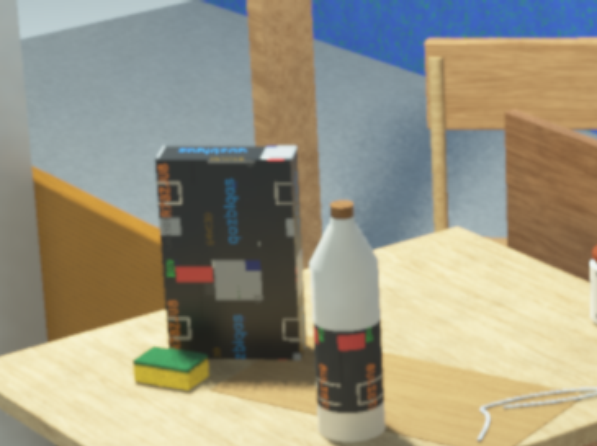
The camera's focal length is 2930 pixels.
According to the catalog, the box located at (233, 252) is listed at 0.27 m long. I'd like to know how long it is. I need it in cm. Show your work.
Physical span = 27.0 cm, as given
No estimate is needed, so the answer is 27.0 cm.
